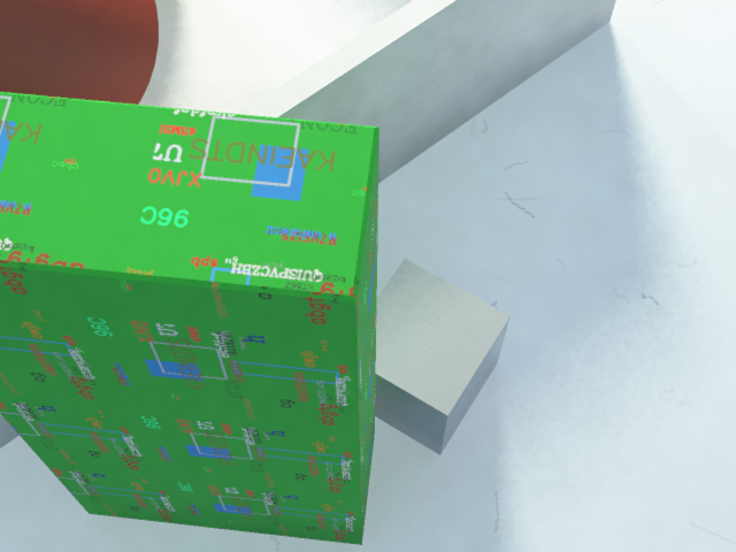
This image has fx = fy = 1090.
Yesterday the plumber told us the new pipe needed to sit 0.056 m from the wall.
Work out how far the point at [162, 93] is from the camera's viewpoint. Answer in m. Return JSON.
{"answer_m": 0.404}
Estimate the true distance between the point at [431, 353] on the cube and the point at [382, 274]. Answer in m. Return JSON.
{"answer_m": 0.06}
